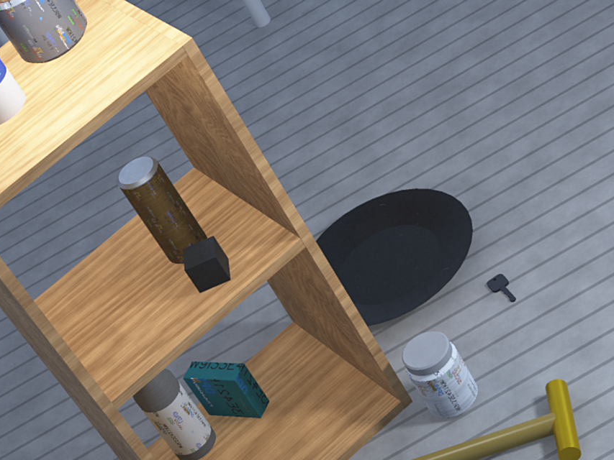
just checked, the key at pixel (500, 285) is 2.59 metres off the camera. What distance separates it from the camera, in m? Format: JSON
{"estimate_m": 2.59}
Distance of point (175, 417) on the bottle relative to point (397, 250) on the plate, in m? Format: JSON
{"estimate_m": 0.46}
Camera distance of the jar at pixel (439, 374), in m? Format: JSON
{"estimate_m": 2.39}
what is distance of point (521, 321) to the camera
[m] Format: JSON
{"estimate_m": 2.52}
